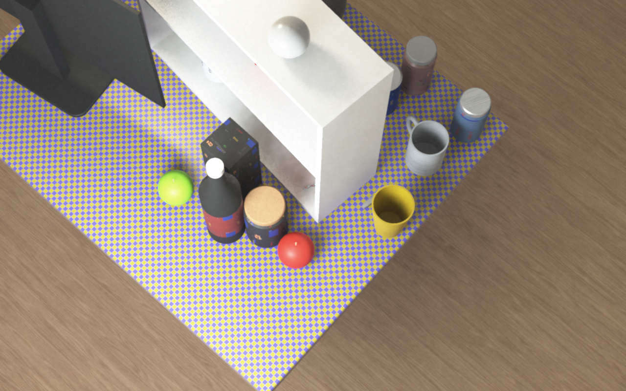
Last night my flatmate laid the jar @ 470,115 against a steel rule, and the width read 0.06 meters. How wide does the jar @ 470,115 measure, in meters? 0.06 meters
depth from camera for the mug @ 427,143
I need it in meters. Around 2.07 meters
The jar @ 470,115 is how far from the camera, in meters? Around 1.96 meters
